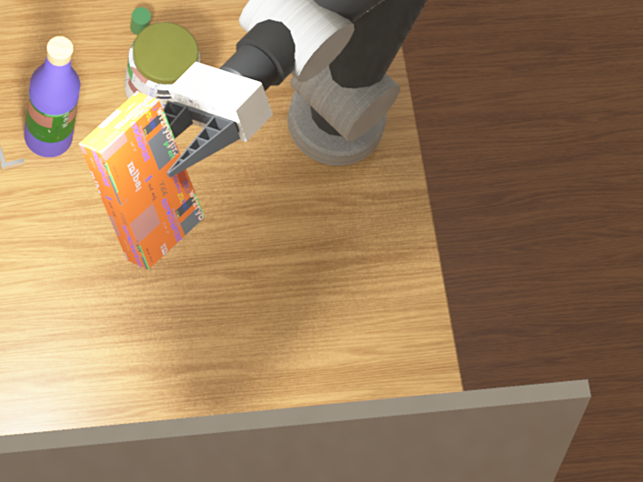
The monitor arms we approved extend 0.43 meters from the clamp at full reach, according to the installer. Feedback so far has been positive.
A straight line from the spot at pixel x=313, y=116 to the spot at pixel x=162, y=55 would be 0.2 meters long.
